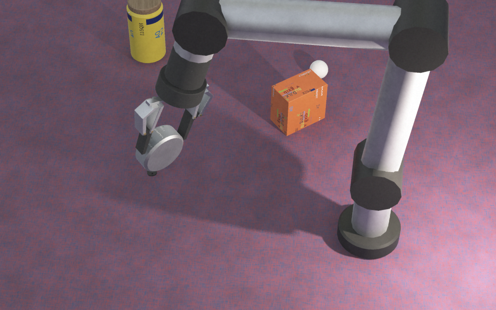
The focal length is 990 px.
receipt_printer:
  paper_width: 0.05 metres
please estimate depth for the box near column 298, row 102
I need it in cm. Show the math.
True span ≈ 12.9 cm
Opposite edges: (270, 115), (327, 88)
Span in pixels = √((327 − 270)² + (115 − 88)²) = 63 px
Distance from the camera = focal length × true span ÷ span in pixels = 990 × 12.9 ÷ 63 = 202.7 cm
